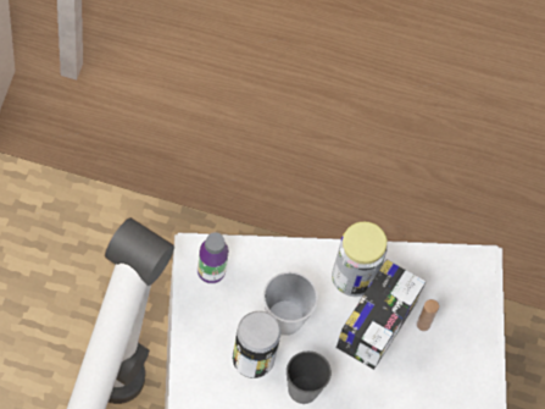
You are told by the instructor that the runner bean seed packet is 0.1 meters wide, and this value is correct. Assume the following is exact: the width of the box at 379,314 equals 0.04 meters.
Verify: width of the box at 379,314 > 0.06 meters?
no

